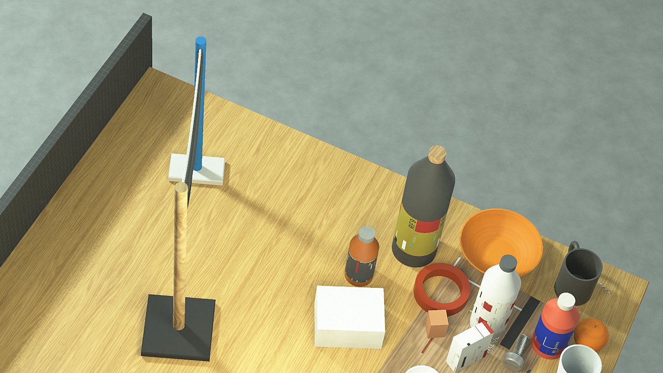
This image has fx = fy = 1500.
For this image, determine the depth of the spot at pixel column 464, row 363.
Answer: around 2.75 m
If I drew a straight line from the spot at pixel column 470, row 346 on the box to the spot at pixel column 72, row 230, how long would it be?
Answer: around 0.79 m
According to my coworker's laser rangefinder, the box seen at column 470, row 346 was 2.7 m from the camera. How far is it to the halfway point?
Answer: 1.35 m
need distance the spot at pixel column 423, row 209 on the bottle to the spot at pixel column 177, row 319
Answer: around 0.49 m
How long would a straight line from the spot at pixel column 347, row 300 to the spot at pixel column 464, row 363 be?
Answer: around 0.24 m
